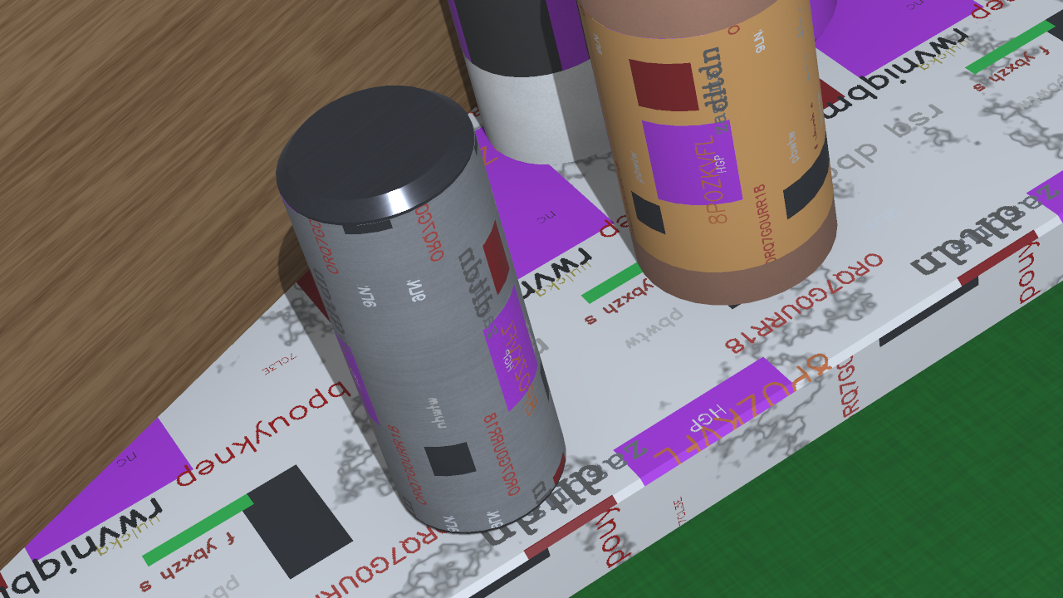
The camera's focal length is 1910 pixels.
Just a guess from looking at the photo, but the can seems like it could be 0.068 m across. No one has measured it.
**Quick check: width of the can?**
0.051 m.

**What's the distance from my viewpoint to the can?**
0.498 m.

